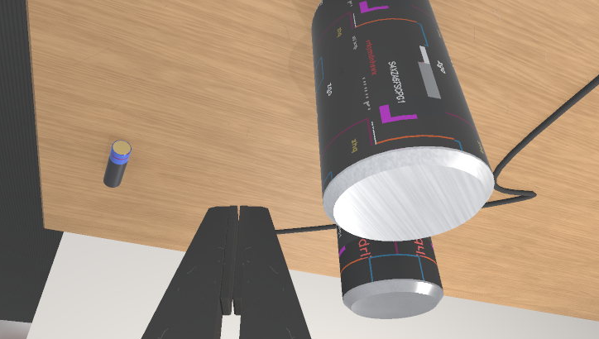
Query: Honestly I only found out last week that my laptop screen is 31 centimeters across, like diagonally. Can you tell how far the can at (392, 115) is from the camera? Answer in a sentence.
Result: I'd say 15.4 centimeters.
